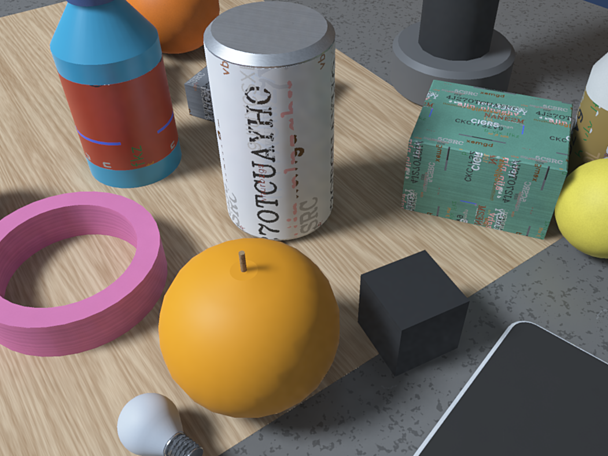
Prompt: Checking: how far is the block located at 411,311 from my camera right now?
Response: 28.3 cm

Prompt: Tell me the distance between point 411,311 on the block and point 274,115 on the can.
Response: 11.6 cm

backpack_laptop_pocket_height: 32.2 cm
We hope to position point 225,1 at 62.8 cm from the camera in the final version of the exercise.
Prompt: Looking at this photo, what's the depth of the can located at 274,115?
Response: 30.6 cm

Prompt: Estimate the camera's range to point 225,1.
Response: 61.6 cm

